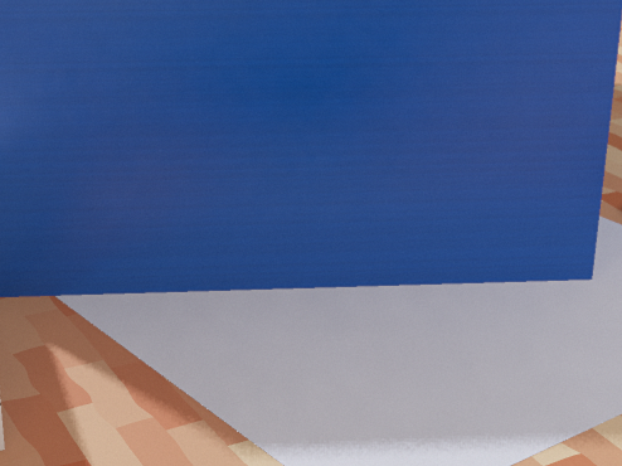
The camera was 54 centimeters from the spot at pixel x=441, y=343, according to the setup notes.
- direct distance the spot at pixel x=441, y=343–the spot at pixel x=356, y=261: 6.2 centimeters.
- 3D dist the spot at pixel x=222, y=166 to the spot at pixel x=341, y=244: 6.4 centimeters.
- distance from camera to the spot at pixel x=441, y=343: 54 centimeters.
